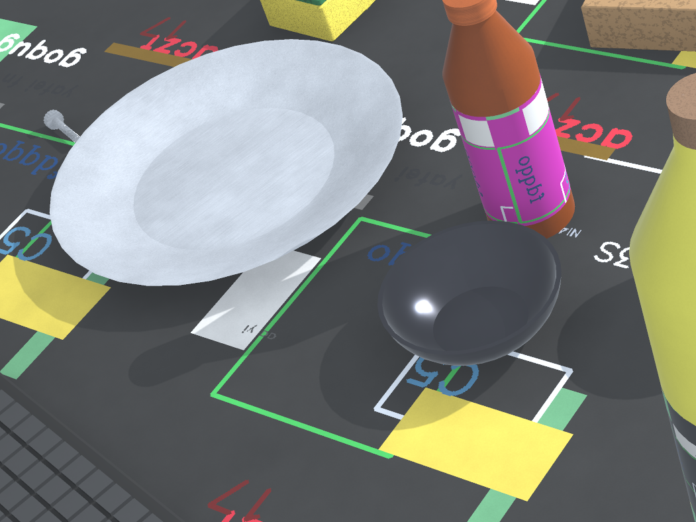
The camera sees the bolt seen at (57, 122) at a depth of 139 centimeters.
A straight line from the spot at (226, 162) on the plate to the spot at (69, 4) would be 31 centimeters long.
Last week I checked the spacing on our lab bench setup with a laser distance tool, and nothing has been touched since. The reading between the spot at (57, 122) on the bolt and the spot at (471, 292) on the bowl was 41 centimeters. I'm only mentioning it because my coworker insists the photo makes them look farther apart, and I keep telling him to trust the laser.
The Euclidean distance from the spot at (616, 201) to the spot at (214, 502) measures 32 centimeters.
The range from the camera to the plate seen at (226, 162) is 130 centimeters.
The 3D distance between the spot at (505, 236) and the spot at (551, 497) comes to 19 centimeters.
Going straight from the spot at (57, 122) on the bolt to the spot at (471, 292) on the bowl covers 41 centimeters.
